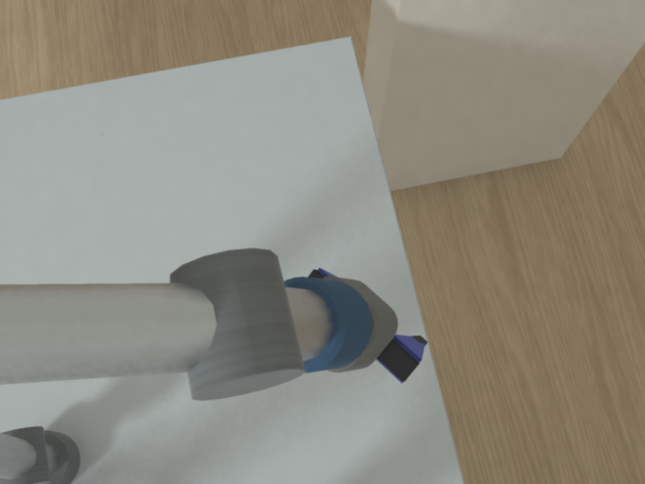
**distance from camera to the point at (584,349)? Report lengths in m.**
1.687 metres

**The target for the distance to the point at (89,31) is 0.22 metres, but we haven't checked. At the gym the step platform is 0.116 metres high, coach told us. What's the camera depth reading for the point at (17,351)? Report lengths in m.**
0.289 metres

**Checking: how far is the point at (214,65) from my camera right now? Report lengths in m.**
1.04 metres

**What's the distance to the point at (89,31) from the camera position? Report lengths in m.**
1.936 metres

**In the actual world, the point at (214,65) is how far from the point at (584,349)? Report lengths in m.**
1.09 metres

